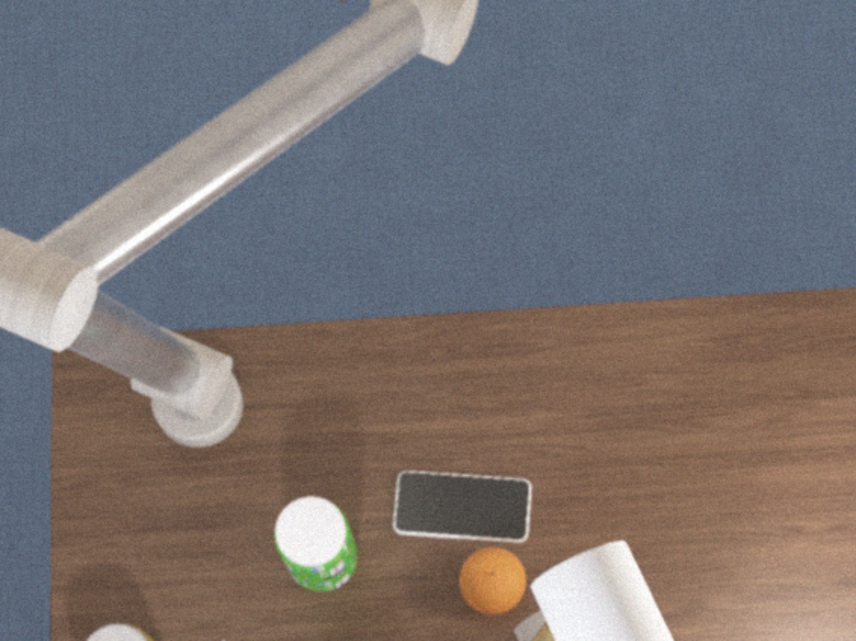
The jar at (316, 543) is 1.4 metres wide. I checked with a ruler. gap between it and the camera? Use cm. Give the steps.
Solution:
1.4 metres can't be right, so I'll go by the picture.
True span ≈ 7.3 cm
Endpoints: (283, 560), (348, 527)
Span in pixels = √((348 − 283)² + (560 − 527)²) = 73 px
Focal length ≈ 1840 px
Distance from the camera = focal length × true span / span in pixels = 1840 × 7.3 / 73 = 184.0 cm
